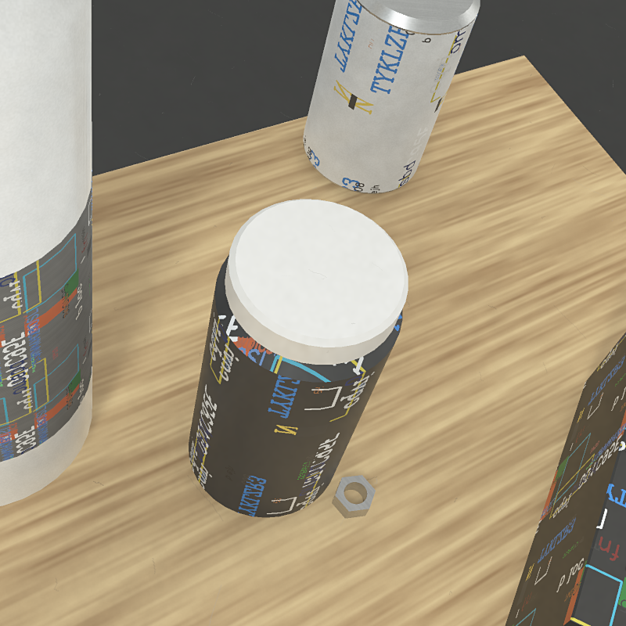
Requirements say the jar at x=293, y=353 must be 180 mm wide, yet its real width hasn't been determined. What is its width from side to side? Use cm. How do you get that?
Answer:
Distance from the camera ≈ 34.5 cm
Edge pixels: (209, 321), (370, 395)
Size in the image = √((370 − 209)² + (395 − 321)²) = 177 px
Focal length ≈ 990 px
Real size = distance from the camera × size in the image / focal length = 34.5 × 177 / 990 = 6.2 cm
